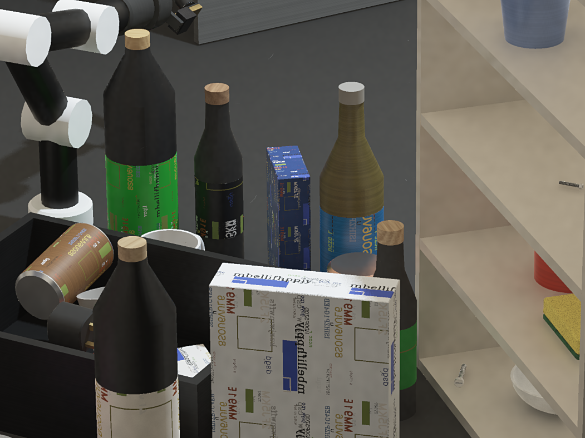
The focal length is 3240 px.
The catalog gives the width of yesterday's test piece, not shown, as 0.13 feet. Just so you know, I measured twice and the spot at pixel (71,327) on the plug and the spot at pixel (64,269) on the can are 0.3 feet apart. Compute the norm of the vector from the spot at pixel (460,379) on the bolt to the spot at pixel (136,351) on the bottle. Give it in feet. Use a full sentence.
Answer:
In the real scene, the spot at pixel (460,379) on the bolt and the spot at pixel (136,351) on the bottle are separated by 1.3 feet, point to point.
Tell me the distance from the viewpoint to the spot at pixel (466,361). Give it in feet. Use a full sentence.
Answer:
The scene depth at the spot at pixel (466,361) is 10.2 feet.
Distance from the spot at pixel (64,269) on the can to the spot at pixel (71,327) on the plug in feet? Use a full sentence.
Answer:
The straight-line distance between the spot at pixel (71,327) on the plug and the spot at pixel (64,269) on the can is 0.3 feet.
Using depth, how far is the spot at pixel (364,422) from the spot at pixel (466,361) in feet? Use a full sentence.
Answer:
The vector from the spot at pixel (364,422) to the spot at pixel (466,361) has a length of 1.2 feet.
